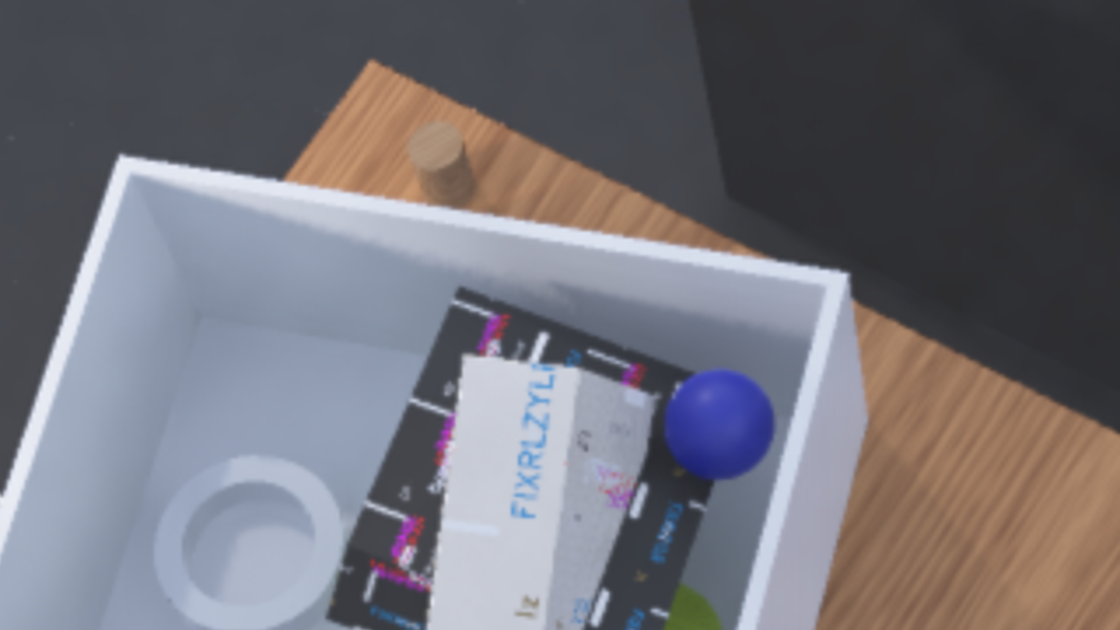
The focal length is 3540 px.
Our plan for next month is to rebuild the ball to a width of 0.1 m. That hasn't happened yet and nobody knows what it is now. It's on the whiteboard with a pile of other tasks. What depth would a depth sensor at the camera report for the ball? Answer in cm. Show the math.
Real size ≈ 5.3 cm
Opposite edges: (666, 425), (771, 425)
Size in the image = 771 − 666 = 105 px
Depth = focal length × real size ÷ size in the image = 3540 × 5.3 ÷ 105 = 178.7 cm
